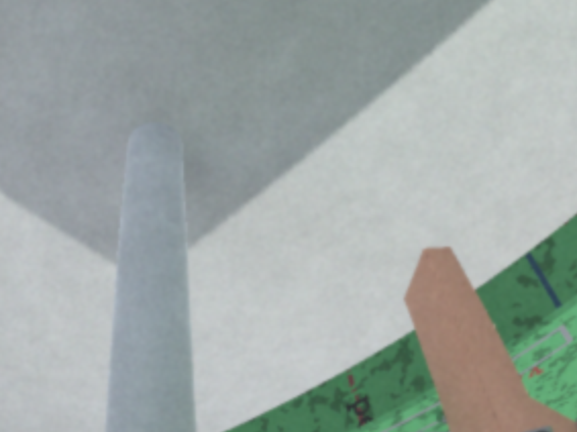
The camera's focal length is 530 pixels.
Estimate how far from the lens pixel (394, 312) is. Around 1.293 m
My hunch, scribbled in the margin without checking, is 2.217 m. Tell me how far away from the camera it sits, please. Around 1.293 m
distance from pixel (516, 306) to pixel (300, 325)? Around 1.095 m
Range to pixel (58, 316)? Around 1.097 m
